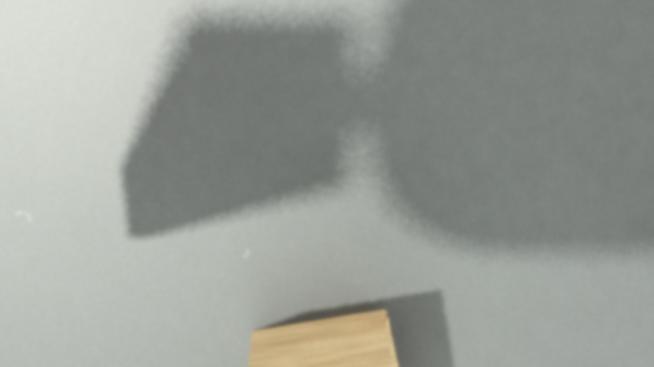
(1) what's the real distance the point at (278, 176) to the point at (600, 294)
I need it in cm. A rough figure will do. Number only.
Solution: 7
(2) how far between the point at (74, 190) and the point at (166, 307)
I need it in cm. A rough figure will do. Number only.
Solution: 3
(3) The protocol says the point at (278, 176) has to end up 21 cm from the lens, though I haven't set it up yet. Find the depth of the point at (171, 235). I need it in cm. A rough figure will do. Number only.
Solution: 15
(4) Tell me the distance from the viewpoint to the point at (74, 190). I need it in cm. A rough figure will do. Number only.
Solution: 15
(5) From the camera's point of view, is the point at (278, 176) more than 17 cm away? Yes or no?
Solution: no
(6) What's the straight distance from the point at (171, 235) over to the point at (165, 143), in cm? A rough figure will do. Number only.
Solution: 2
